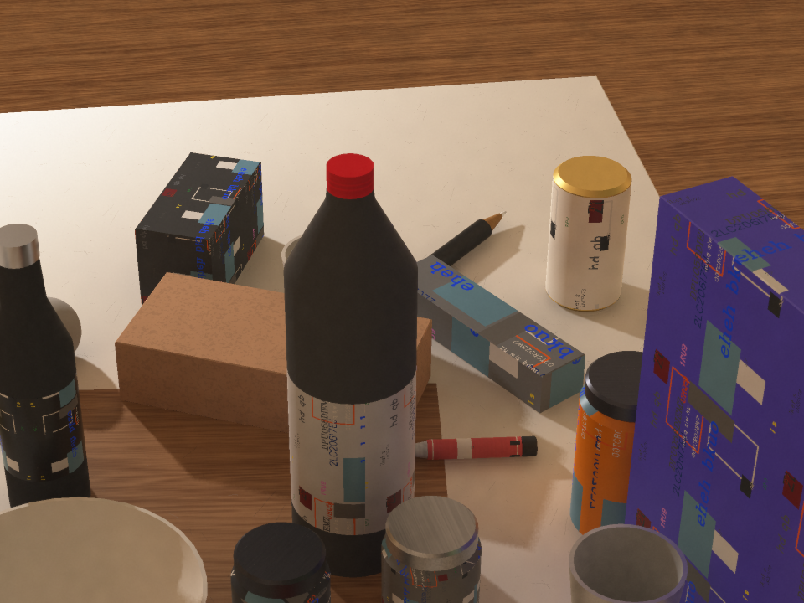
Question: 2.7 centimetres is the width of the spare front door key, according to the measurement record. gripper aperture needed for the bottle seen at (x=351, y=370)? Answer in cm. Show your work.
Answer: Distance from the camera ~ 117.4 cm
Opposite edges: (286, 365), (415, 365)
Size in pixels = 415 - 286 = 129 px
Focal length ~ 1760 px
Actual size = distance from the camera * size in pixels / focal length = 117.4 * 129 / 1760 = 8.6 cm
